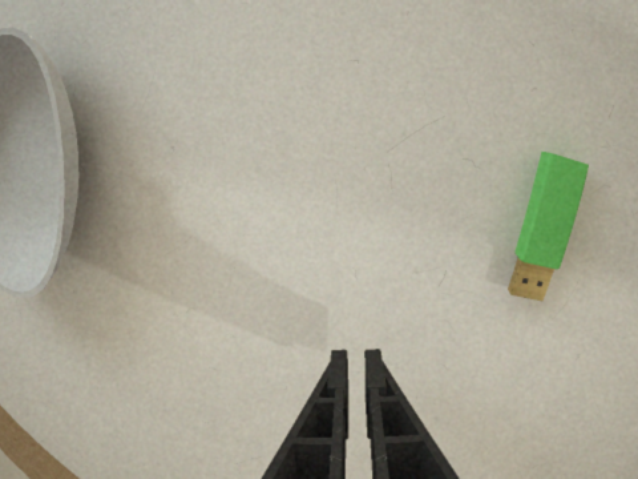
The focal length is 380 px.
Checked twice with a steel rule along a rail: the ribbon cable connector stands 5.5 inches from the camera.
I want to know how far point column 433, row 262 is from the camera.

about 4.6 inches

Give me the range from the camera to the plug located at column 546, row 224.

about 3.8 inches

